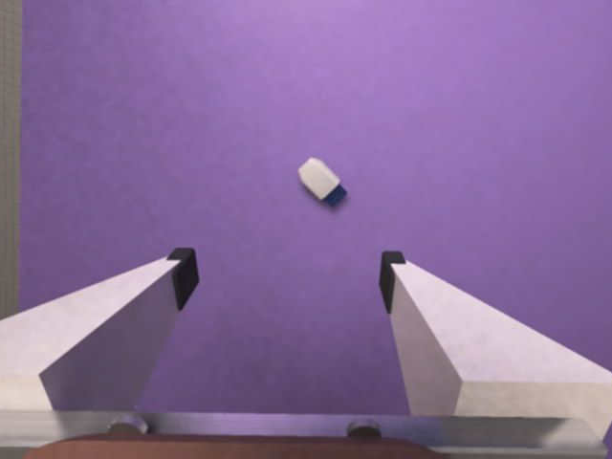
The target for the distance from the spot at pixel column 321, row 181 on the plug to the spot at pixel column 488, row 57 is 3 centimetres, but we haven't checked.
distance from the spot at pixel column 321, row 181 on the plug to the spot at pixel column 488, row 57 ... 12 centimetres.
